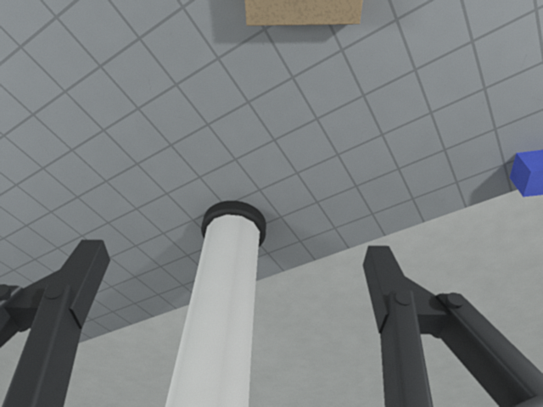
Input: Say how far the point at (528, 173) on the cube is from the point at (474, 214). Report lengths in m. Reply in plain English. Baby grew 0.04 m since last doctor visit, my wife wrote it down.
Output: approx 1.01 m
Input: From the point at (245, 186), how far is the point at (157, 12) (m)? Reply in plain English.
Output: I get 0.22 m.
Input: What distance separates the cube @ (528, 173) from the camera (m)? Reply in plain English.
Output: Looks like 0.43 m.
